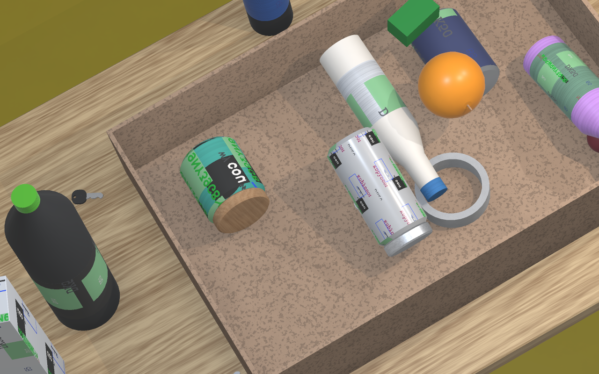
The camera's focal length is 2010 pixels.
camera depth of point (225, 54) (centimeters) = 269
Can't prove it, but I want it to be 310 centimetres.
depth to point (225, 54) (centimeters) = 269
